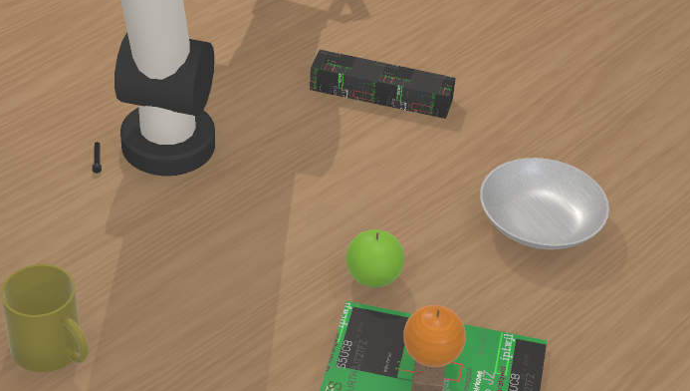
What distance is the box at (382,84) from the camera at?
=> 6.2 ft
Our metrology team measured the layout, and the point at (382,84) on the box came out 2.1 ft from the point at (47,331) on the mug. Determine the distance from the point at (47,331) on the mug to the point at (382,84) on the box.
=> 2.1 ft
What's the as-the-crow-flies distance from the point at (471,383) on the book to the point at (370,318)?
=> 0.5 ft
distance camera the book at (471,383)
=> 5 ft
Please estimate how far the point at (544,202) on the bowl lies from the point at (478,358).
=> 1 ft
